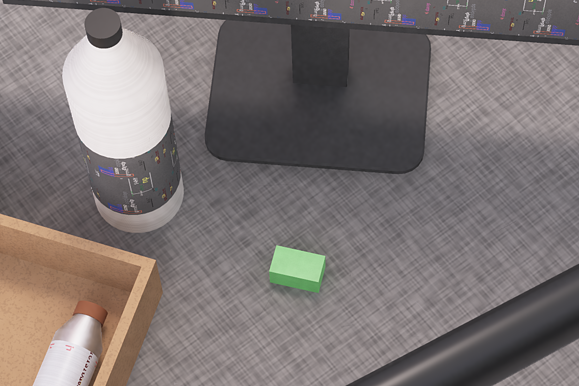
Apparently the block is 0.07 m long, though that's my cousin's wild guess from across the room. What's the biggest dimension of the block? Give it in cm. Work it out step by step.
Depth ≈ 162.4 cm
Endpoints: (271, 263), (323, 274)
Apparent size = √((323 - 271)² + (274 - 263)²) = 53 px
Focal length ≈ 1710 px
Real size = depth · apparent size / focal length = 162.4 · 53 / 1710 = 5.0 cm
